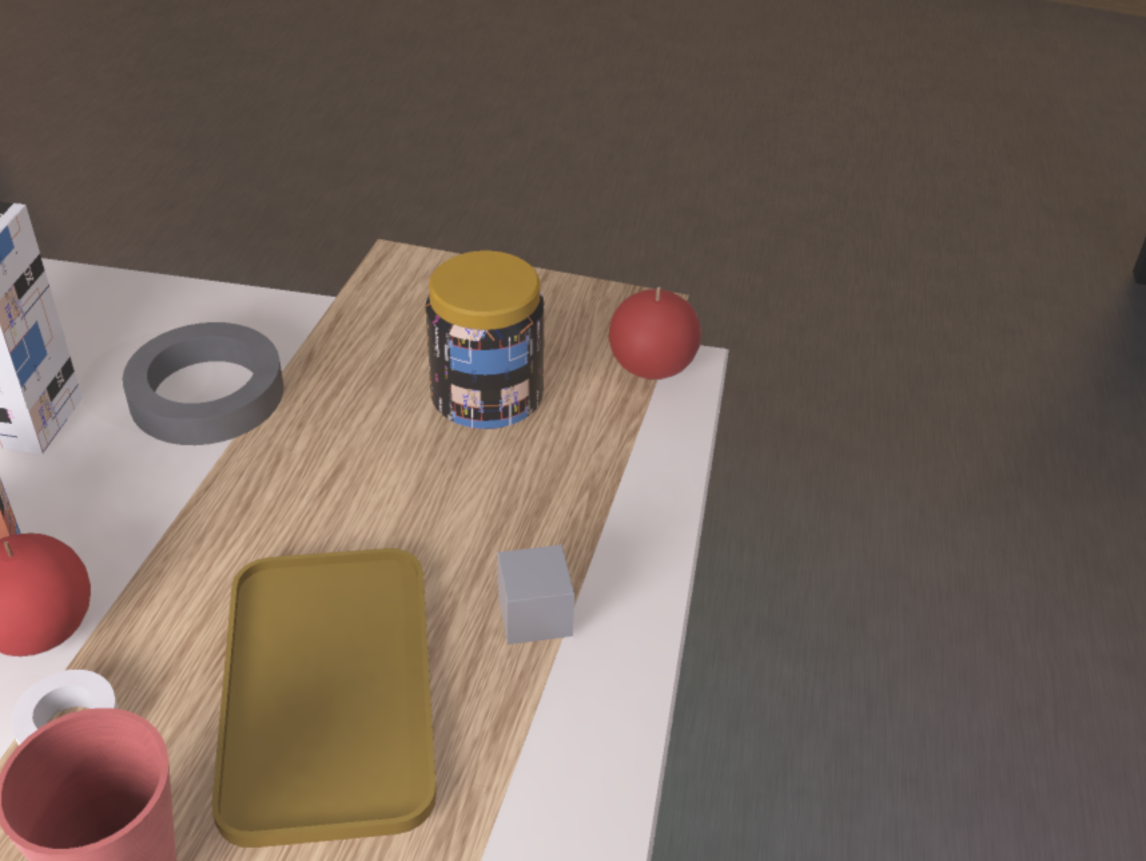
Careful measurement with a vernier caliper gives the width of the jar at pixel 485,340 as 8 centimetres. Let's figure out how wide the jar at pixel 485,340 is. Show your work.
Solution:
Real size = 8.0 cm (as stated)
So the width is 8.0 cm.
